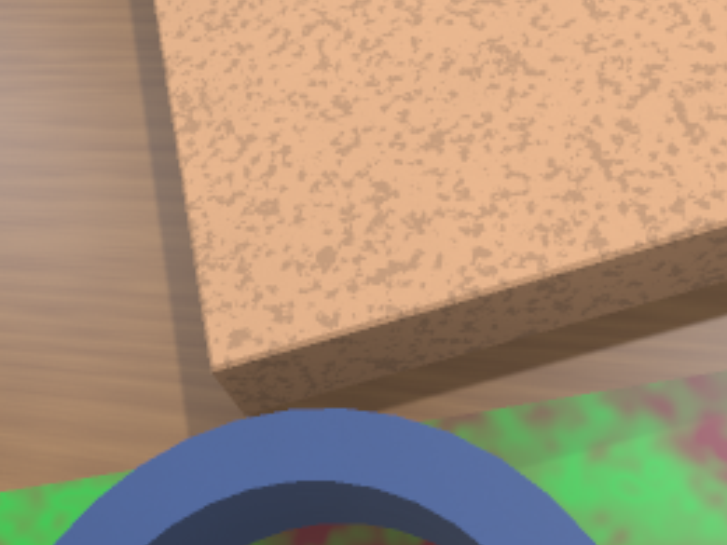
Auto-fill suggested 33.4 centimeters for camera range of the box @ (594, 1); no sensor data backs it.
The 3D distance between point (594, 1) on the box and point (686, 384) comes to 7.5 centimeters.
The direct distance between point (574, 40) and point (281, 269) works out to 7.1 centimeters.
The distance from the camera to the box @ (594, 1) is 18.4 centimeters.
